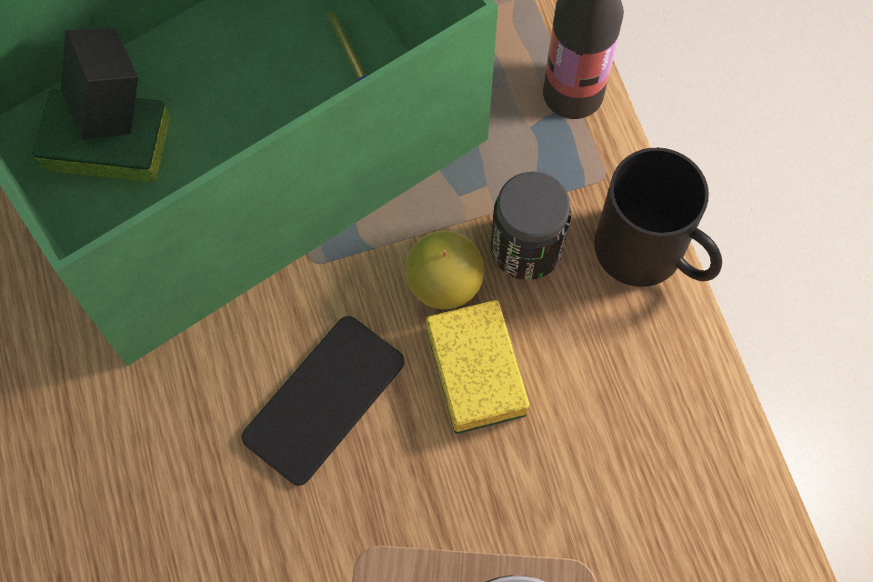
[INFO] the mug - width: 9 cm
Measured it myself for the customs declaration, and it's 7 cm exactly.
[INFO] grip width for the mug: 7 cm
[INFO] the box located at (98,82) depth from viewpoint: 83 cm
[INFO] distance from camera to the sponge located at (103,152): 88 cm
